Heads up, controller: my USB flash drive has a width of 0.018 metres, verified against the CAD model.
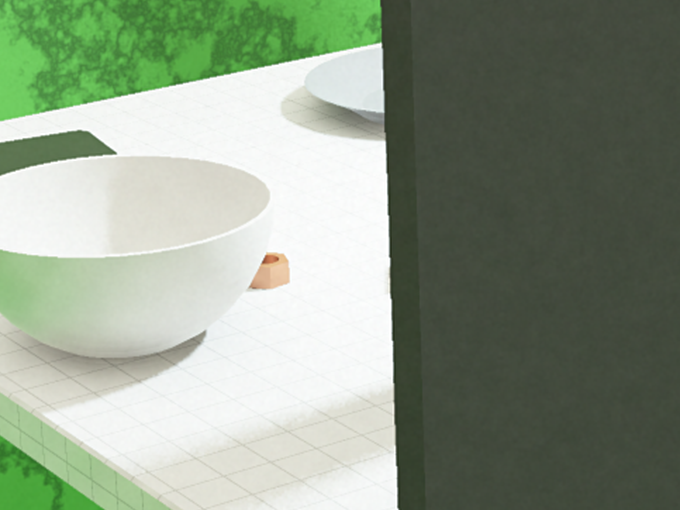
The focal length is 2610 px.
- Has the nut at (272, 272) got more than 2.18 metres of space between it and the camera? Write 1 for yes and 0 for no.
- 0
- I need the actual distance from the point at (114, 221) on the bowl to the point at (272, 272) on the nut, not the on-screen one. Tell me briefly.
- ~0.1 metres
